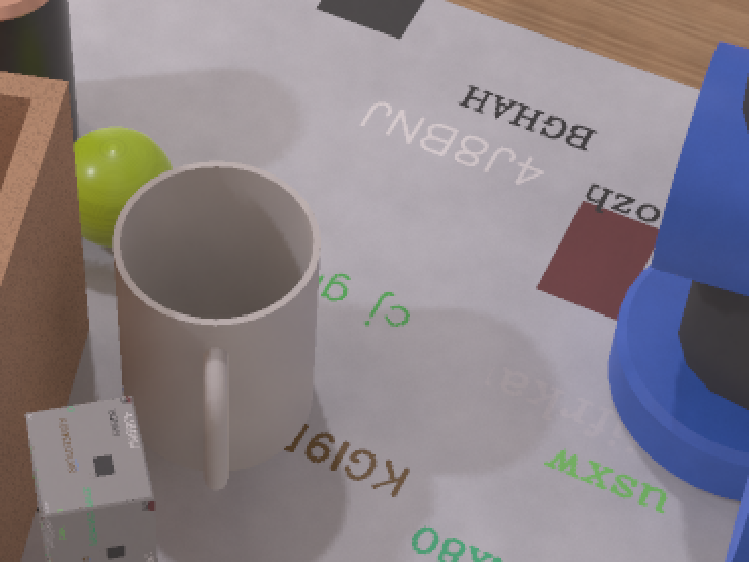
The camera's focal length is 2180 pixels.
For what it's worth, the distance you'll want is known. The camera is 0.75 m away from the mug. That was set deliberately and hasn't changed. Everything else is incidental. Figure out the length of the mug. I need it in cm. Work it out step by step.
Depth = 75.0 cm, as given
Endpoints: (216, 163), (216, 487)
Apparent size = 487 - 163 = 324 px
Real size = depth * apparent size / focal length = 75.0 * 324 / 2180 = 11.1 cm
